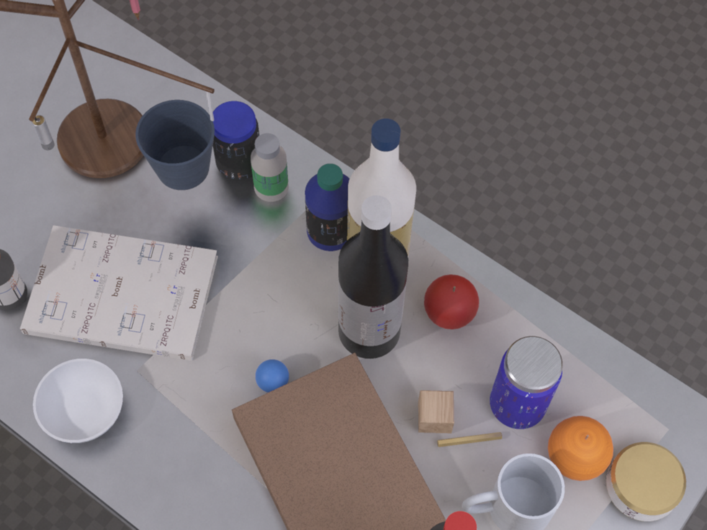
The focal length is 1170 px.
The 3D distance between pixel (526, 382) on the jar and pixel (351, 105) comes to 1.32 m.
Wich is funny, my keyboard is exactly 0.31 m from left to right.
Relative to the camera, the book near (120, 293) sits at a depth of 1.43 m.
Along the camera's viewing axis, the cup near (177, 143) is 1.43 m out.
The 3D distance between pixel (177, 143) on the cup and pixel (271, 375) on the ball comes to 0.31 m.
